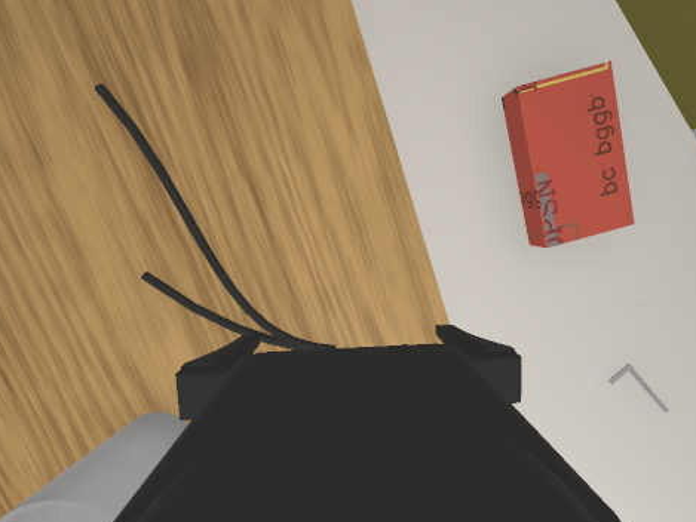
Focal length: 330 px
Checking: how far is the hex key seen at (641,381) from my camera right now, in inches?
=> 11 in
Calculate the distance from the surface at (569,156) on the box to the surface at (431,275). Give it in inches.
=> 5 in
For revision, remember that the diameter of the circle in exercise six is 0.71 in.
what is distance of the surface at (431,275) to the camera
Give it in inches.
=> 10.3 in
